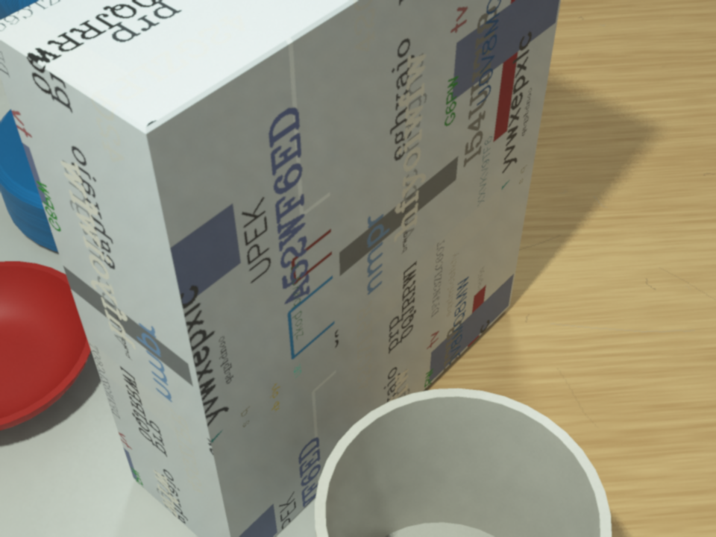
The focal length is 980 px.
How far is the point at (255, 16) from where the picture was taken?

22.8 centimeters.

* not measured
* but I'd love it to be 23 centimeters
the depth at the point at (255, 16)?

22.8 centimeters.

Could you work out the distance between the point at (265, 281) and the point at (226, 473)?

7.2 centimeters.

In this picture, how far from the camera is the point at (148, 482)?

36.1 centimeters.

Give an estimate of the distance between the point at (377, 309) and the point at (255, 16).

12.6 centimeters.

